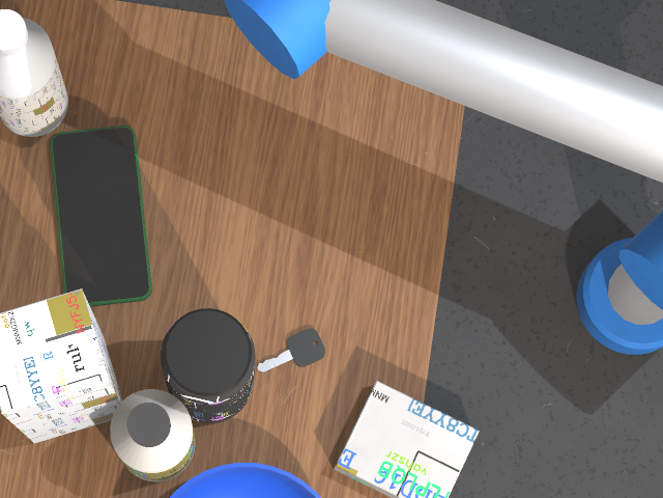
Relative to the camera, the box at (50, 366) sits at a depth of 119.7 centimetres.
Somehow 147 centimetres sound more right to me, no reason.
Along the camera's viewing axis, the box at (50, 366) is 119.7 centimetres out.
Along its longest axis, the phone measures 14.1 centimetres.
